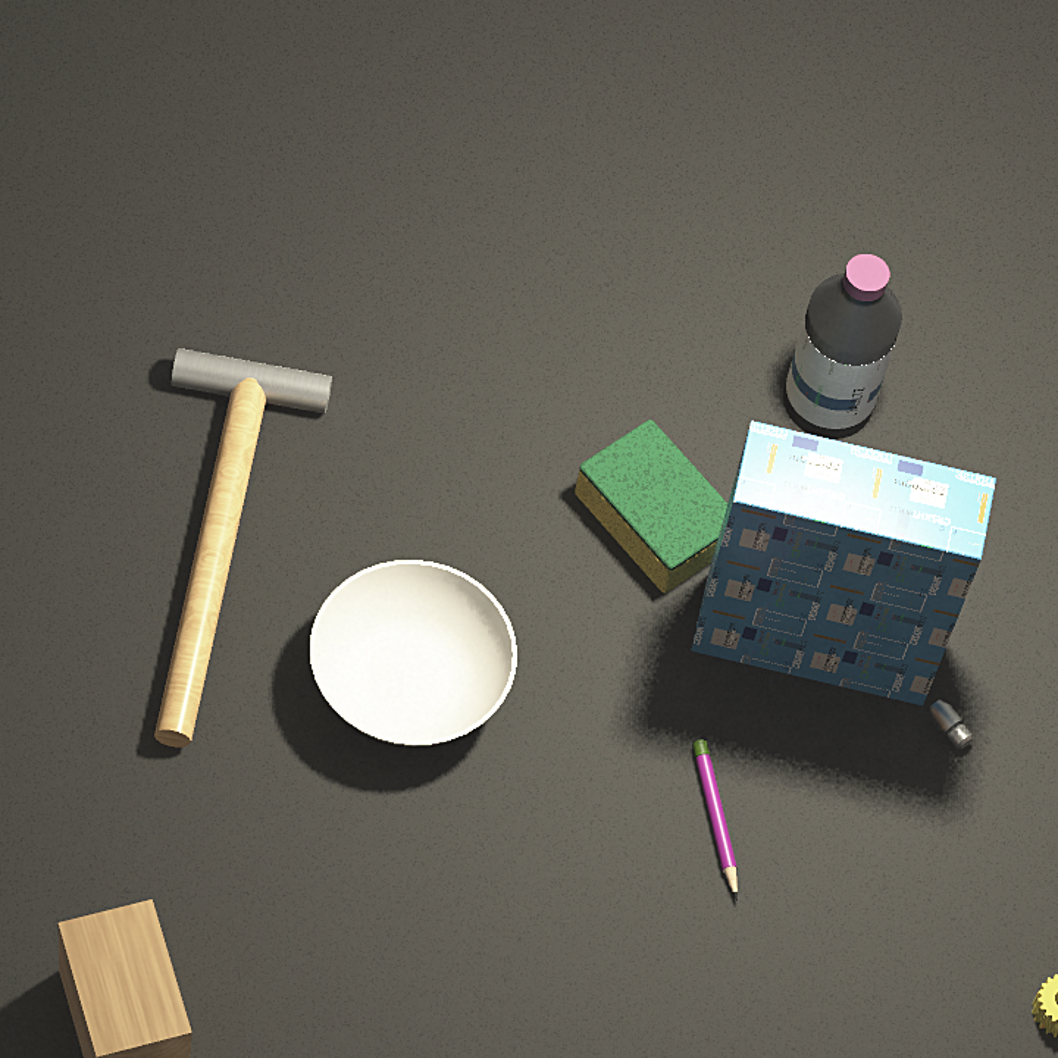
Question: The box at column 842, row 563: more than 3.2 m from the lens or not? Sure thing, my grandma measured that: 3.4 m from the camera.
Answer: yes

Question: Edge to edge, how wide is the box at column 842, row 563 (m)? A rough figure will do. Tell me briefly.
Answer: 0.2 m wide.

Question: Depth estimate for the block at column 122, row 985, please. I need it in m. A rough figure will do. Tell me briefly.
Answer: 3.3 m from the camera.

